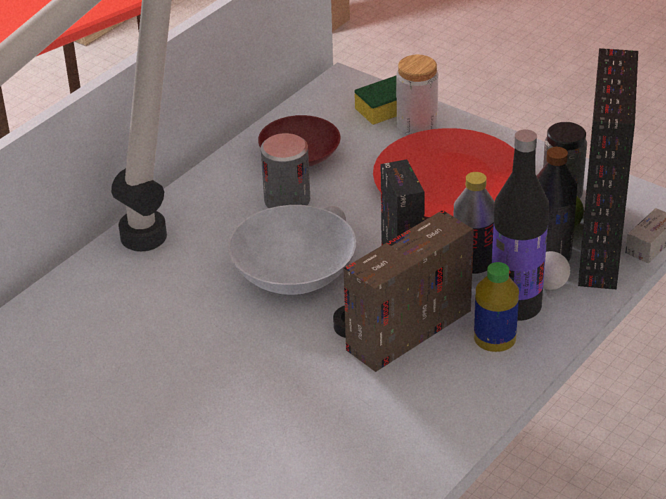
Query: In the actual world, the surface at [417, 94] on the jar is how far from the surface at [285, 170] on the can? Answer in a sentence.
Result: The segment joining the surface at [417, 94] on the jar and the surface at [285, 170] on the can has a length of 0.3 m.
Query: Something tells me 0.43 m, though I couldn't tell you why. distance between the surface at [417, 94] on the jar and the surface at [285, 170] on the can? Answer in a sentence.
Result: In the real scene, the surface at [417, 94] on the jar and the surface at [285, 170] on the can are separated by 0.3 m, point to point.
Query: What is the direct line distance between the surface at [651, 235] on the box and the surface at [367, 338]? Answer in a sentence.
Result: The direct distance between the surface at [651, 235] on the box and the surface at [367, 338] works out to 0.49 m.
